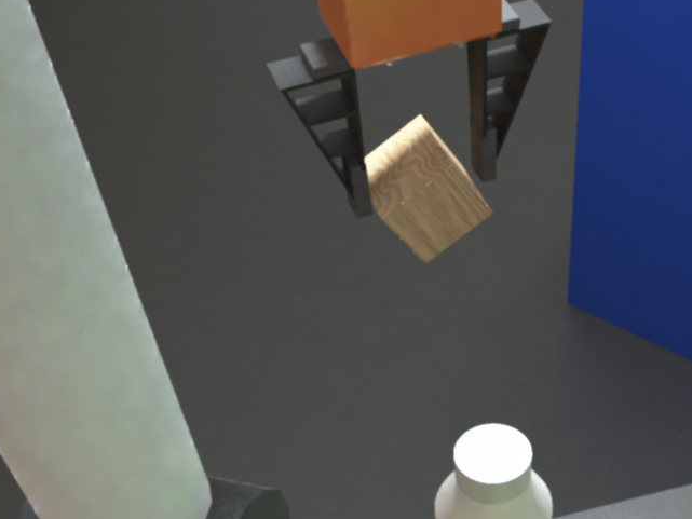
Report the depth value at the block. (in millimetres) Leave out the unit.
547
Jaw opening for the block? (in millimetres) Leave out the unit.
48
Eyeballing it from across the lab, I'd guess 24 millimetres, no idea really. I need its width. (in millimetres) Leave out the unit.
48
